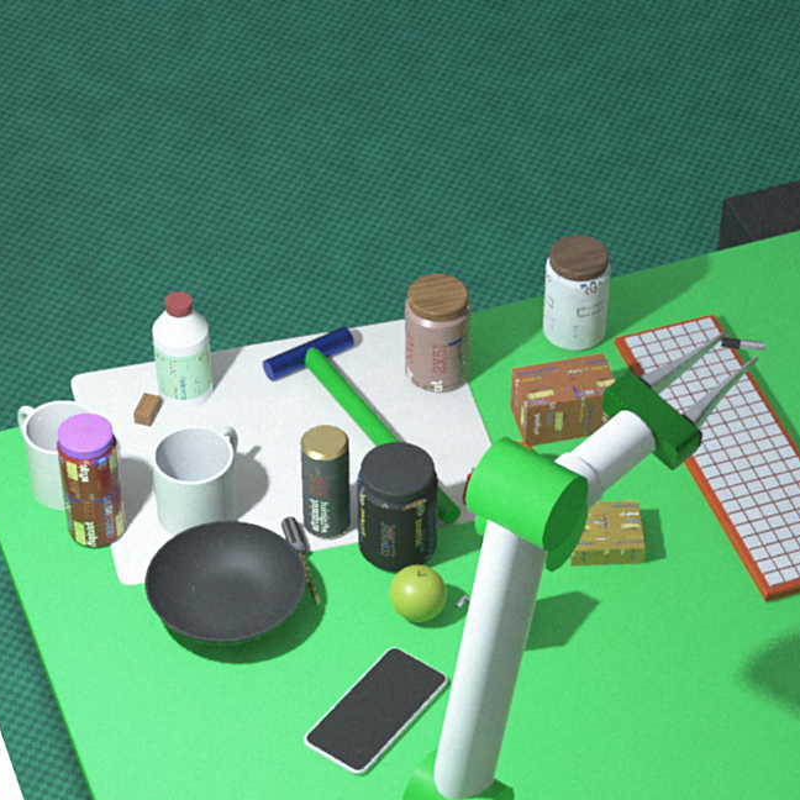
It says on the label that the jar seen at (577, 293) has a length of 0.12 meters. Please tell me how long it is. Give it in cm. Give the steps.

Physical size = 12.0 cm (your figure)
No estimate is needed, so the answer is 12.0 cm.
